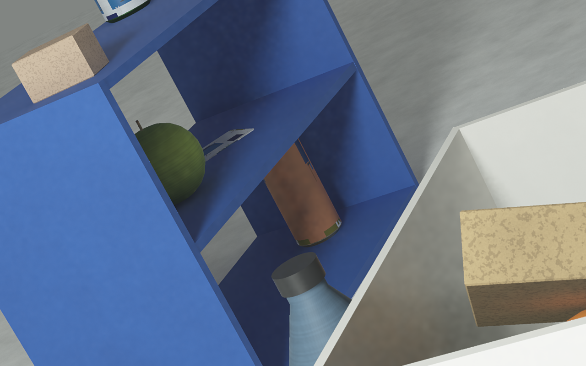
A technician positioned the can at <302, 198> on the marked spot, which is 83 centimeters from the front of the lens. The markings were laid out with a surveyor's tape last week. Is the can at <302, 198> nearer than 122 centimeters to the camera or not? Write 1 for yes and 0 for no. 1
